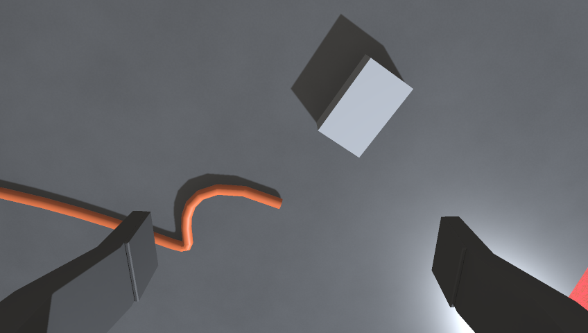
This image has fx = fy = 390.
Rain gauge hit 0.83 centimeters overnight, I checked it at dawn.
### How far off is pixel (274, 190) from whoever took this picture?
roughly 22.4 centimeters

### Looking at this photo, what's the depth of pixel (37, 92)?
roughly 20.2 centimeters

